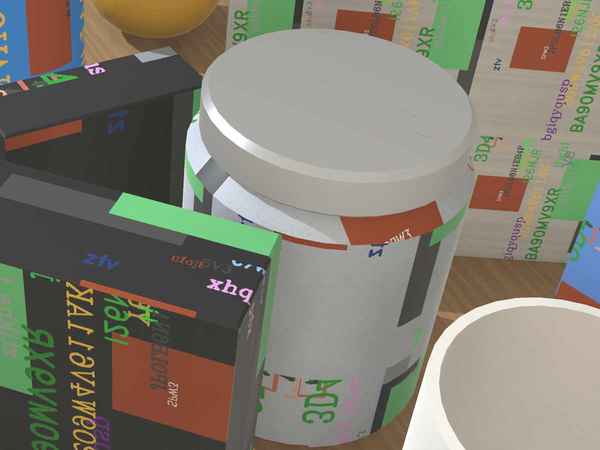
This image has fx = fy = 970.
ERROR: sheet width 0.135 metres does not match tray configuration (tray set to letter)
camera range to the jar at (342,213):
0.254 metres
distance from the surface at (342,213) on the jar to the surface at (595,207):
0.064 metres
